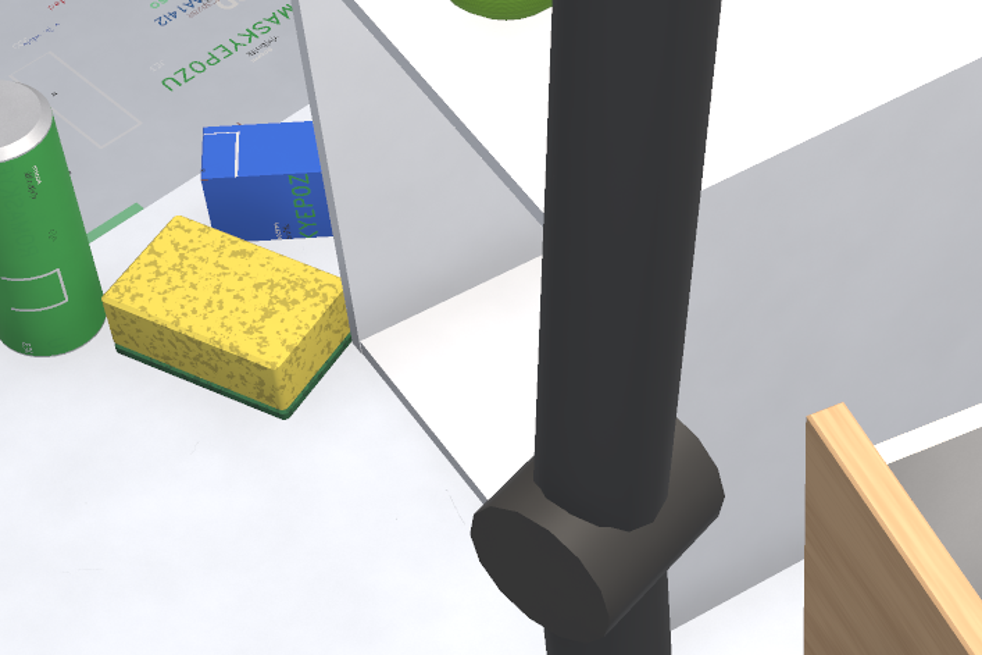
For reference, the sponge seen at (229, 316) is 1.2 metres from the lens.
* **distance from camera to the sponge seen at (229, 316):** 1.2 metres
